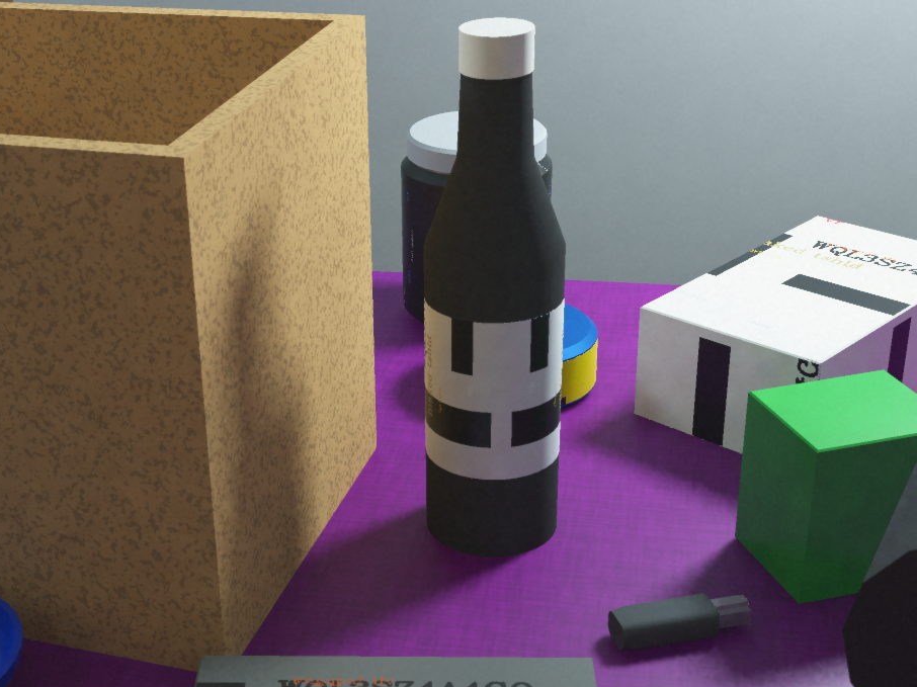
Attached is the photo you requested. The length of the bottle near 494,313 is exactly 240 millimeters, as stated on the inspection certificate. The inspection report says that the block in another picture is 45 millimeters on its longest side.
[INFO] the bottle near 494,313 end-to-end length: 240 millimeters.
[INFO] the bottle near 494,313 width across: 60 millimeters.
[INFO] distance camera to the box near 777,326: 782 millimeters.
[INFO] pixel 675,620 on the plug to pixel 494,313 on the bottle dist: 148 millimeters.
